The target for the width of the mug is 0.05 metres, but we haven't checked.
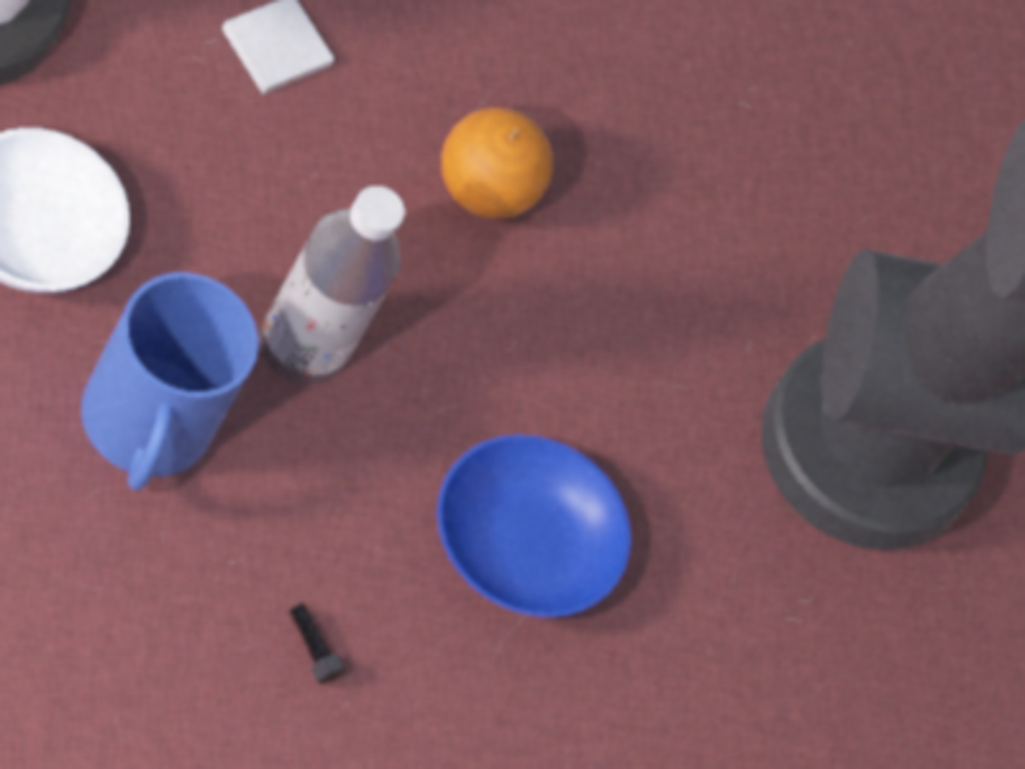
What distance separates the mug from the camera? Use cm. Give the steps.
Actual size ≈ 8.2 cm
Edge pixels: (106, 348), (223, 412)
Apparent size = √((223 - 106)² + (412 - 348)²) = 133 px
Focal length ≈ 6580 px
Depth = focal length · actual size / apparent size = 6580 · 8.2 / 133 = 405.7 cm
